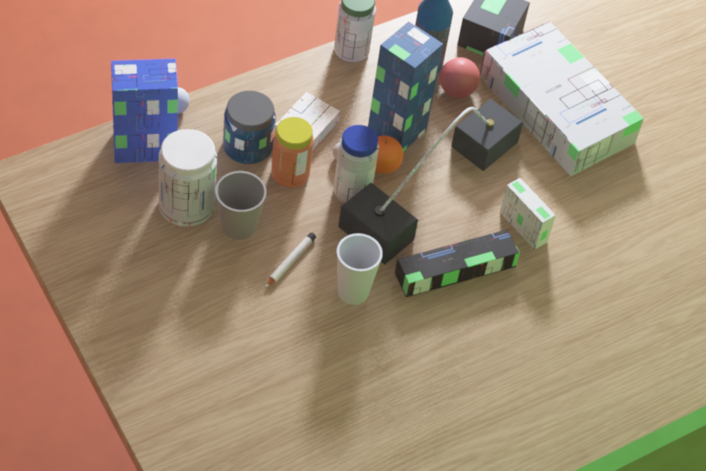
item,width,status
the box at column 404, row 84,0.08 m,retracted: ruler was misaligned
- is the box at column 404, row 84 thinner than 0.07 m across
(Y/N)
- N
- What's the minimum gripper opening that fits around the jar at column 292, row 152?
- 0.06 m
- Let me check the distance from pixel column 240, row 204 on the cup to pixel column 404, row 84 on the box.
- 0.31 m
